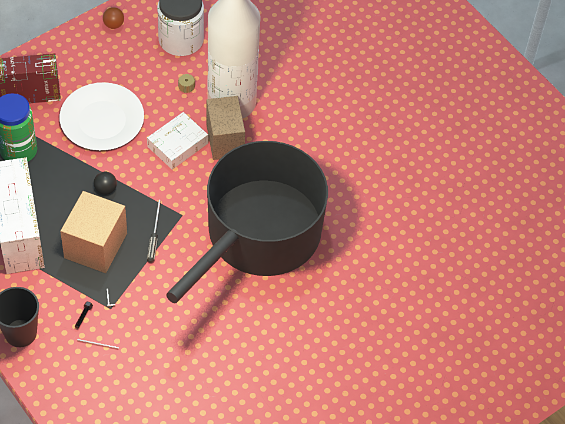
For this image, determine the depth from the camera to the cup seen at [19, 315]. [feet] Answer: About 8.2 ft.
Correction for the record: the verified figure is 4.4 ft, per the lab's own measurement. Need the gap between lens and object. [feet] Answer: It's 4.4 ft away.
